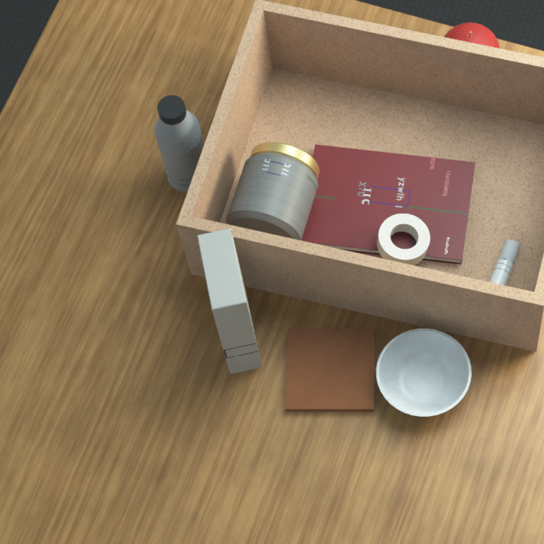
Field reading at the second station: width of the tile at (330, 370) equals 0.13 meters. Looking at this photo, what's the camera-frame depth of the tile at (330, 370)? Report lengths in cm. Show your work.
Physical size = 13.0 cm (given)
Edges: (286, 369), (373, 370)
Size in pixels = √((373 - 286)² + (370 - 369)²) = 87 px
Focal length ≈ 1570 px
Distance = focal length · physical size / size in pixels = 1570 · 13.0 / 87 = 234.6 cm
